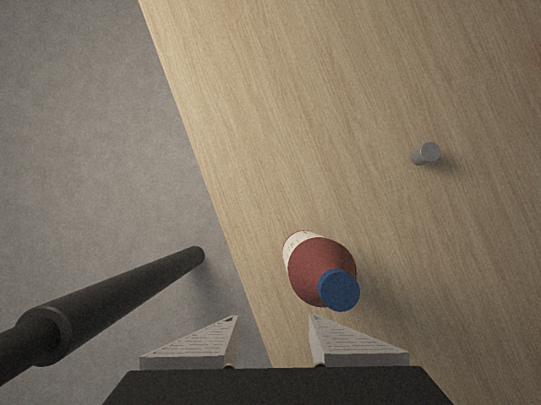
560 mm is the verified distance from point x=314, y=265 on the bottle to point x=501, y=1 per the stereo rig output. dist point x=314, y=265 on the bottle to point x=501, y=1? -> 560 mm
